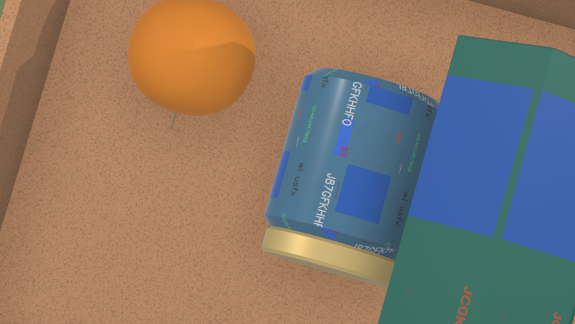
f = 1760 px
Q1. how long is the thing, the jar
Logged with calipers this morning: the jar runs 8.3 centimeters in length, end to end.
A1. 8.3 centimeters

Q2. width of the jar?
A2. 5.8 centimeters

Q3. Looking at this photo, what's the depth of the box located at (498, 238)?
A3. 67.8 centimeters

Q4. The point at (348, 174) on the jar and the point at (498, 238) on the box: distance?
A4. 7.9 centimeters

